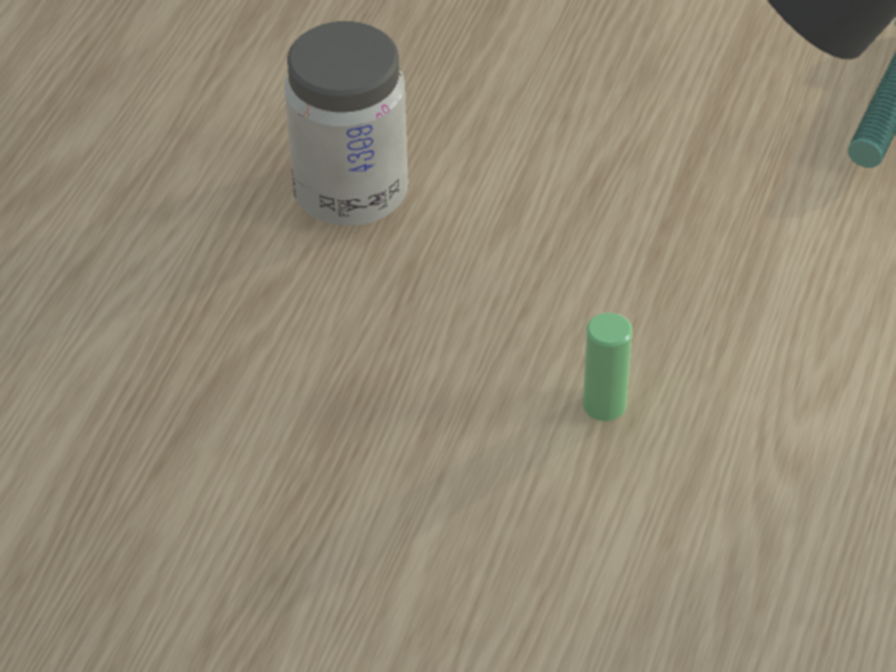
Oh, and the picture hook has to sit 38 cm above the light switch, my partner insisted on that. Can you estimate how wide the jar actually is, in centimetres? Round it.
6
